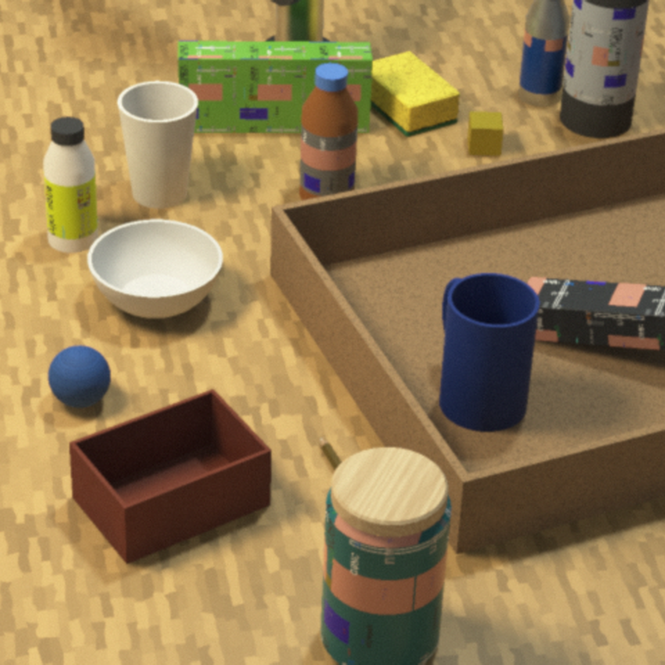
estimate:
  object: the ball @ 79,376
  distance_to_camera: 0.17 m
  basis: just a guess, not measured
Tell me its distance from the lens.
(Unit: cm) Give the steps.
Physical size ≈ 5.0 cm
Edge pixels: (49, 376), (110, 376)
Size in pixels = 110 - 49 = 61 px
Focal length ≈ 2030 px
Depth = focal length · physical size / size in pixels = 2030 · 5.0 / 61 = 166.4 cm
